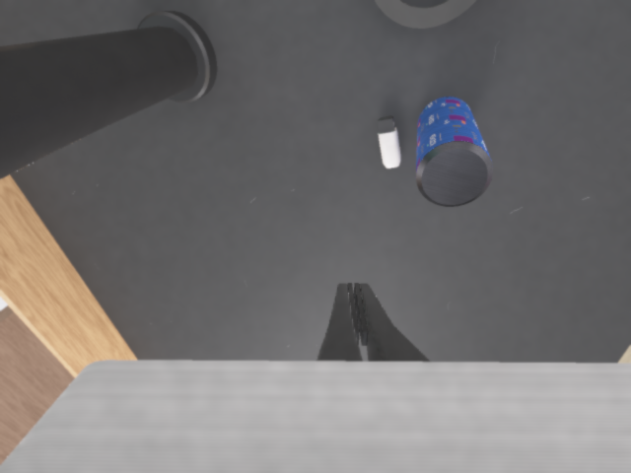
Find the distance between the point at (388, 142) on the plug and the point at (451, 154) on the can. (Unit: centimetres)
13.2
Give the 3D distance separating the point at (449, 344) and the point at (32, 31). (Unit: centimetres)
72.4
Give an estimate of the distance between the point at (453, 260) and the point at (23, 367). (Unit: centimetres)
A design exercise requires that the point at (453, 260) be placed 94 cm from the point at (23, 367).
207.7
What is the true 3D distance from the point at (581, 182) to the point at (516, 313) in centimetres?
20.7
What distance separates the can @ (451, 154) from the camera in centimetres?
23.2
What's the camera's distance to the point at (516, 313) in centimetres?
46.8
